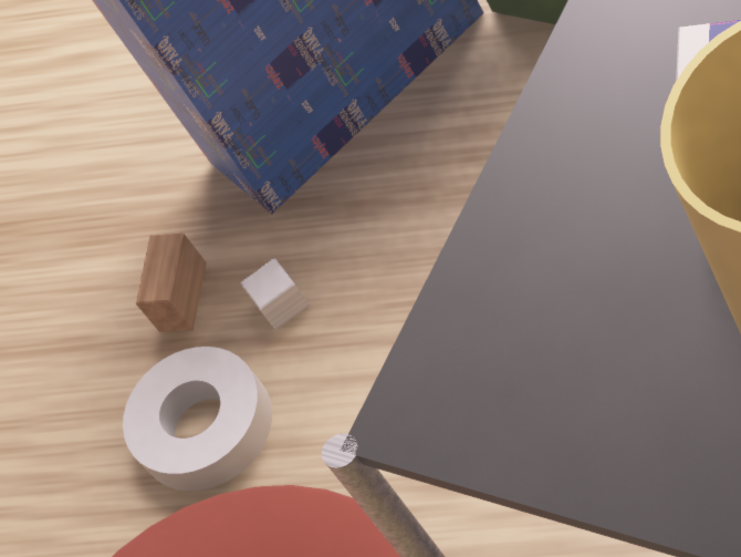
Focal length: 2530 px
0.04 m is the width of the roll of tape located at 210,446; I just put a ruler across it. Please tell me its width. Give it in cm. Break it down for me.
Actual span = 4.0 cm (given)
There's nothing to calculate: the width is 4.0 cm.
